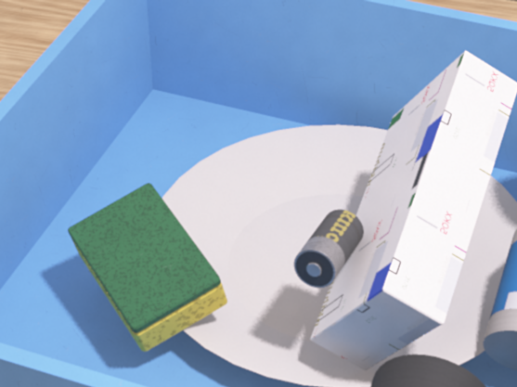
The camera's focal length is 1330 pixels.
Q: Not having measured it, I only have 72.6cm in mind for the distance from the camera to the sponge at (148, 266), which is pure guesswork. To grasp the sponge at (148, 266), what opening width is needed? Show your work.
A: Distance from the camera ≈ 82.3 cm
Endpoints: (105, 293), (190, 237)
Span in the image = sqrt((190 - 105)^2 + (293 - 237)^2) = 102 px
Physical span = distance from the camera * span in the image / focal length = 82.3 * 102 / 1330 = 6.3 cm
